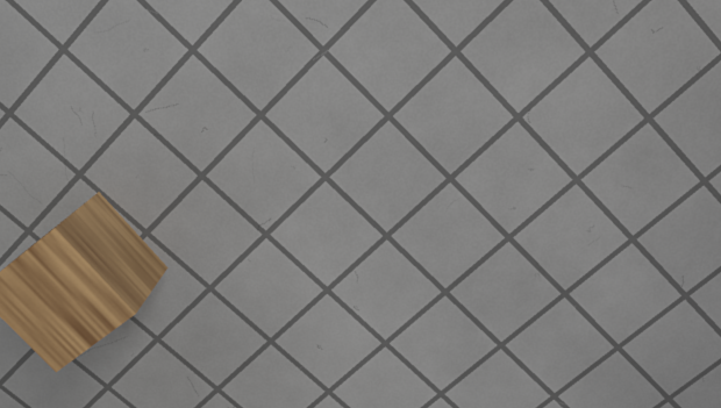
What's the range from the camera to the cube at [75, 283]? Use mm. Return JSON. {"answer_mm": 216}
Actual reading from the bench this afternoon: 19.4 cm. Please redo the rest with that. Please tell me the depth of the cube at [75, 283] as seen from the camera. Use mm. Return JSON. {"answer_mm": 194}
